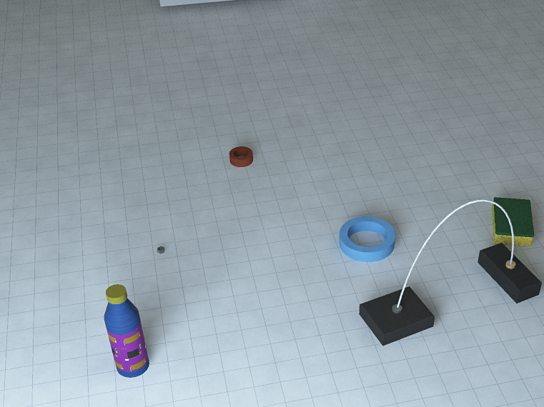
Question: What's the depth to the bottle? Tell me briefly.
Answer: Approximately 128 centimeters.

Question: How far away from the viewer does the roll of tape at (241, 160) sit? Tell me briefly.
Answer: The depth is 177 centimeters.

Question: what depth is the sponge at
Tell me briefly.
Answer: 162 centimeters or so.

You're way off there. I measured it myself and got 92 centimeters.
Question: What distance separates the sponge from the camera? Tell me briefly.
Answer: 92 centimeters.

